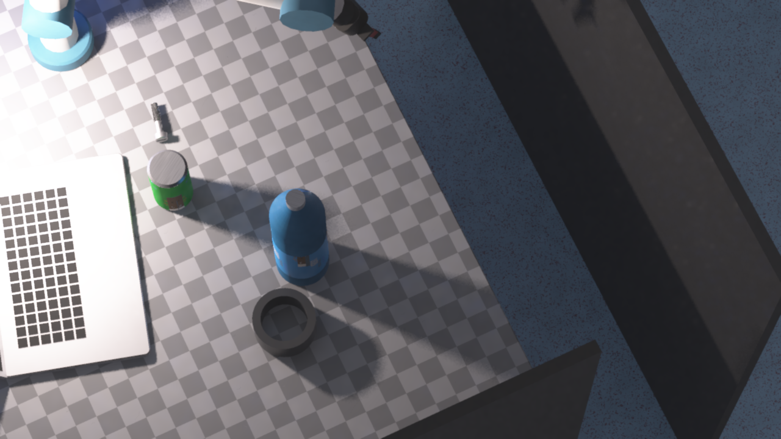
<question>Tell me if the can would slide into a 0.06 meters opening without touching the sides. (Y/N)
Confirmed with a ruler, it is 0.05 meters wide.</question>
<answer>Y</answer>
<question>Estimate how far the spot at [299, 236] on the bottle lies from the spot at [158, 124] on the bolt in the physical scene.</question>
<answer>0.34 meters</answer>
